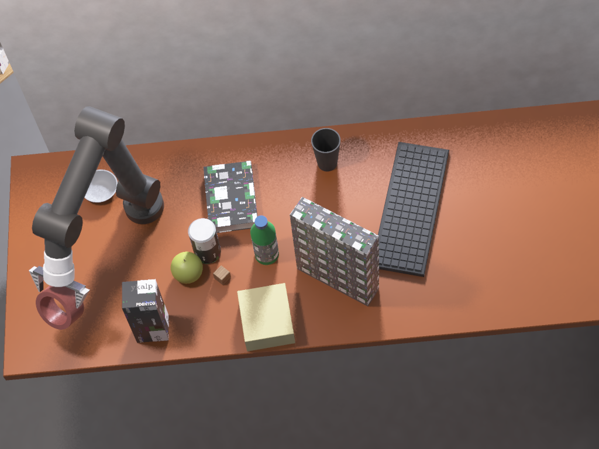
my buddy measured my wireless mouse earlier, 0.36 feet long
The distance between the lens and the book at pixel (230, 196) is 10 feet.
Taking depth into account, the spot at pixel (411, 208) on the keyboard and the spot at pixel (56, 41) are 3 feet apart.
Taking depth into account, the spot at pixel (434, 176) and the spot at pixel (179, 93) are 3 feet apart.
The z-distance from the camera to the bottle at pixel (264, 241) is 10 feet.
